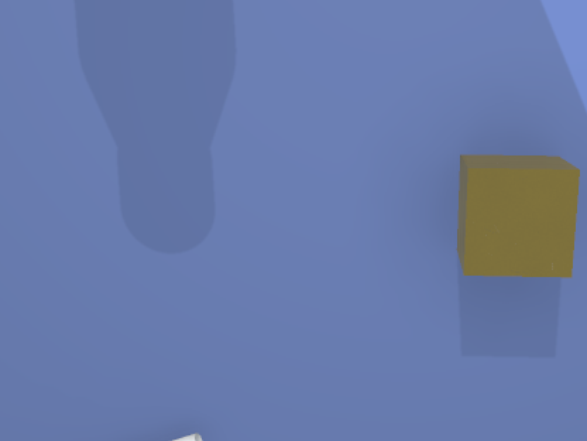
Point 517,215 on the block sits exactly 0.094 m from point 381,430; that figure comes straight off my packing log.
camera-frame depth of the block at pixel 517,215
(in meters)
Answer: approximately 0.203 m
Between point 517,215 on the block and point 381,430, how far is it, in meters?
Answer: 0.094 m
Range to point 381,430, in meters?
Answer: approximately 0.254 m
